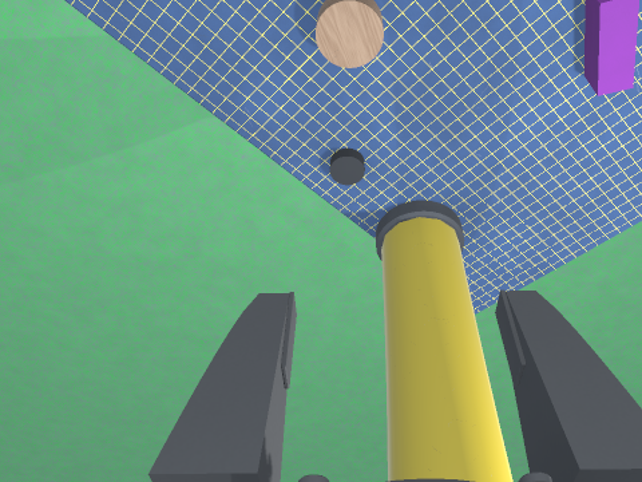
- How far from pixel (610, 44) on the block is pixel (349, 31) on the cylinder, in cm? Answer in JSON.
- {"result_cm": 19.2}
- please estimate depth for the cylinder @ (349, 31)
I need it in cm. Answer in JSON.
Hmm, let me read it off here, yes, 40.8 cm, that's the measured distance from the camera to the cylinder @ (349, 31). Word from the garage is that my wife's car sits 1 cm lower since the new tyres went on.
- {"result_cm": 40.8}
